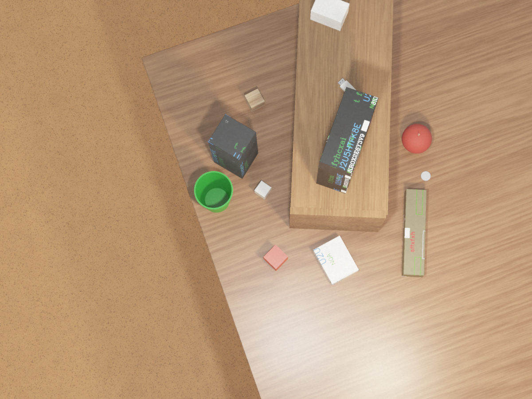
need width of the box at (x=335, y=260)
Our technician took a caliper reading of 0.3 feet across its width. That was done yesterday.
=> 0.3 feet
